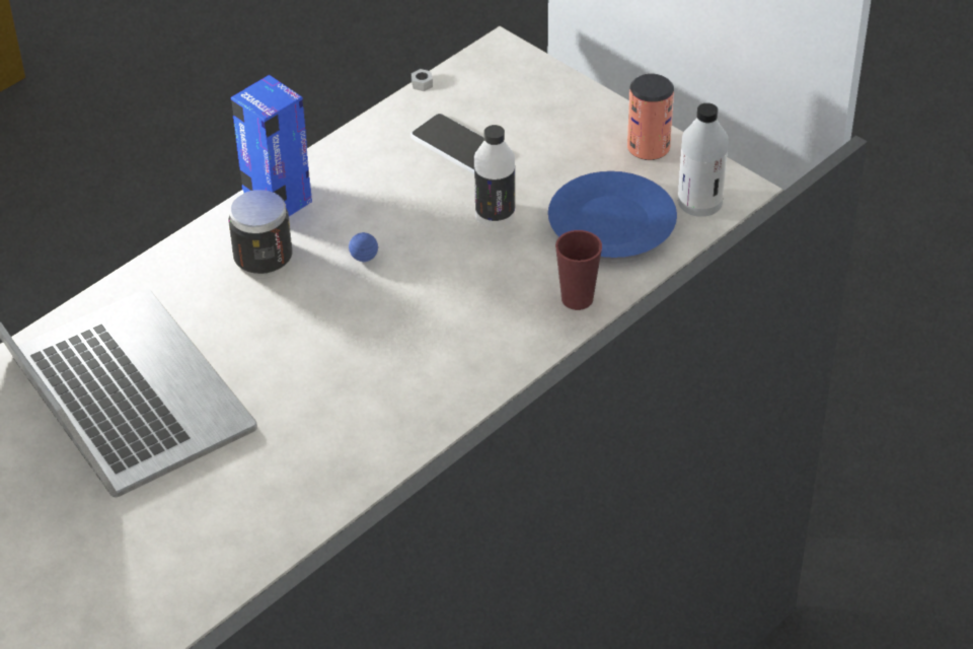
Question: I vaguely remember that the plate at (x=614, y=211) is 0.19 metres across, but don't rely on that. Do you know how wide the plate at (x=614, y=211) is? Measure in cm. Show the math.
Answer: Depth ~ 305.4 cm
Edge pixels: (548, 214), (676, 214)
Size in the image = 676 - 548 = 128 px
Focal length ~ 2070 px
Actual size = depth * size in the image / focal length = 305.4 * 128 / 2070 = 18.9 cm
